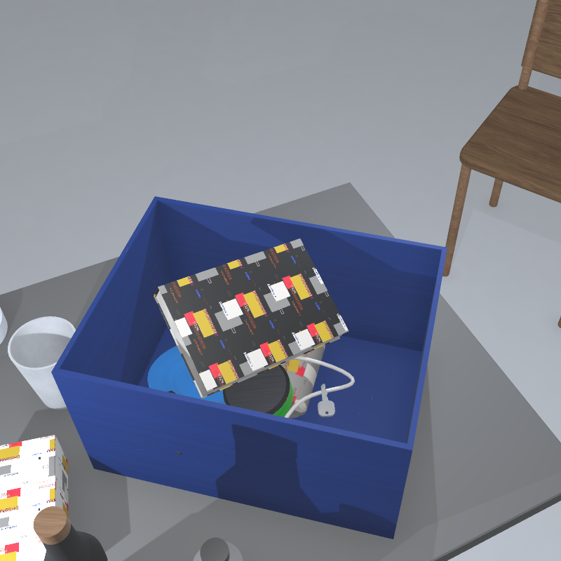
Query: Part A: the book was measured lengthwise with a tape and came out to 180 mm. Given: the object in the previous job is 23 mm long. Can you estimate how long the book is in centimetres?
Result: 18 cm
